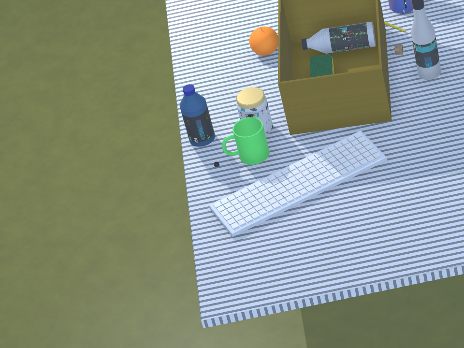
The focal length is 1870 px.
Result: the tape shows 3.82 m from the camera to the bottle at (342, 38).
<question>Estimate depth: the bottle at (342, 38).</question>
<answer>3.82 m.</answer>
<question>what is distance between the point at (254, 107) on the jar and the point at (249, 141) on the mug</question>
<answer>Approximately 0.08 m.</answer>
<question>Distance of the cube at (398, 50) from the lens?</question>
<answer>Approximately 3.8 m.</answer>
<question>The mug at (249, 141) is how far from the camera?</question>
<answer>Approximately 3.61 m.</answer>
